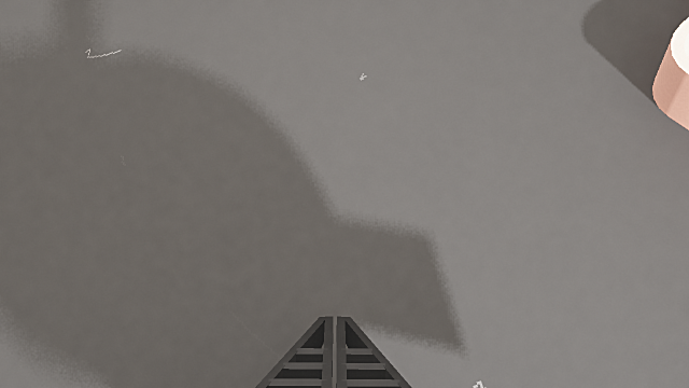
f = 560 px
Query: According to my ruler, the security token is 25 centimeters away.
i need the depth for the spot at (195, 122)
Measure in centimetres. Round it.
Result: 19
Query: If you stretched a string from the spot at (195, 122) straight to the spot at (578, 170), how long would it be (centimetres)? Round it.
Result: 12
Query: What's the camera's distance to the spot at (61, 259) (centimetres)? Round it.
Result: 18
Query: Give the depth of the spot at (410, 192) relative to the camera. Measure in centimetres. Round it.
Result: 16
